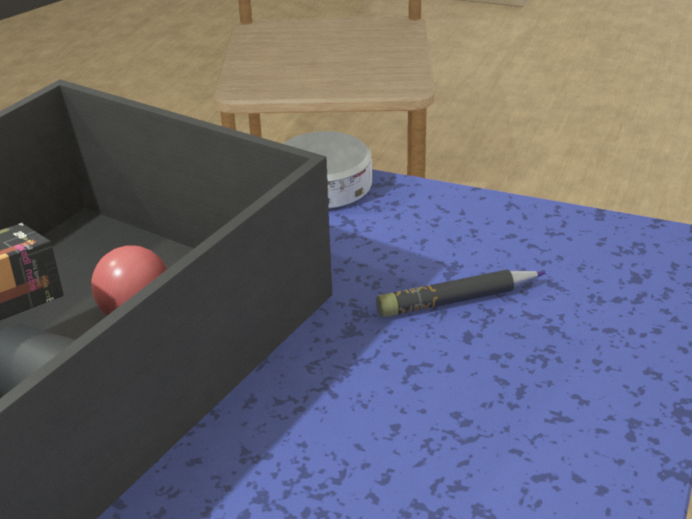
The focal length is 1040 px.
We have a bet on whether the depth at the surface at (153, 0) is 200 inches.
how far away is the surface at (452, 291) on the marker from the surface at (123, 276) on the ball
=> ~9.4 inches.
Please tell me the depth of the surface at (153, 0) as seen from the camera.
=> ~147.7 inches.
